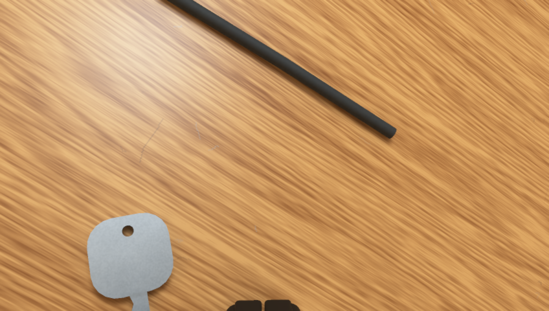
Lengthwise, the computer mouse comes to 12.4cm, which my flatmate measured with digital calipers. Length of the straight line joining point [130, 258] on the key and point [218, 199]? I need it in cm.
3.9
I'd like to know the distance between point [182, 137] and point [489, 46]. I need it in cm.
18.7
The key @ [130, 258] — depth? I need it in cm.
14.2
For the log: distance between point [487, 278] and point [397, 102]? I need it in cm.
9.7
